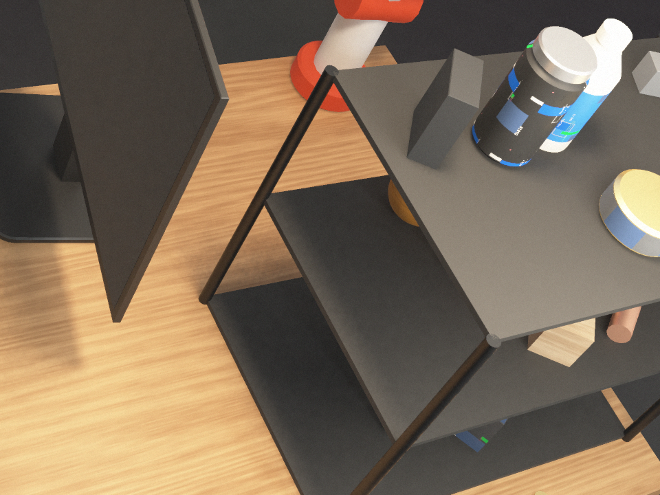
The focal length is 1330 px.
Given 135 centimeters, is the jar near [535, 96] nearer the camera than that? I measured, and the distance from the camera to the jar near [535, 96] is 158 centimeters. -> no
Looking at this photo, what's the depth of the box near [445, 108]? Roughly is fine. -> 155 centimeters
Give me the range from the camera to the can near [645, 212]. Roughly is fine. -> 165 centimeters
